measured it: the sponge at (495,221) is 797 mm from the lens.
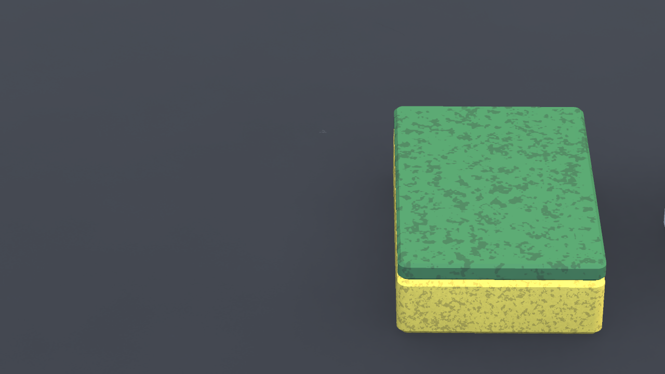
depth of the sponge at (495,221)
797 mm
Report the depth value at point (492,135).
~843 mm
